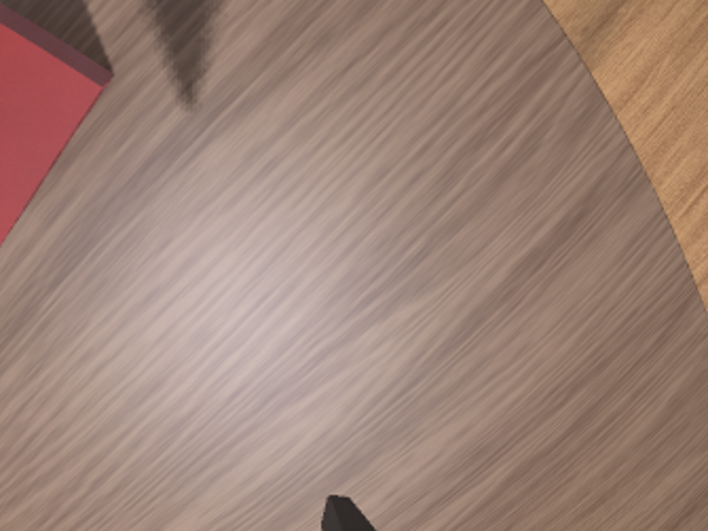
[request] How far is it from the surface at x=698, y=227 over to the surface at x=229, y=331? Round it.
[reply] 58 inches
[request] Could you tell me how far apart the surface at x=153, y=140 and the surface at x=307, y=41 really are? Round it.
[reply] 2 inches
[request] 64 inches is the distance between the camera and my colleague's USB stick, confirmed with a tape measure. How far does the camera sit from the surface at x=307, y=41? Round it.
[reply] 7 inches
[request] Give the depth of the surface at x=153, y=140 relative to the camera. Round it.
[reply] 7 inches
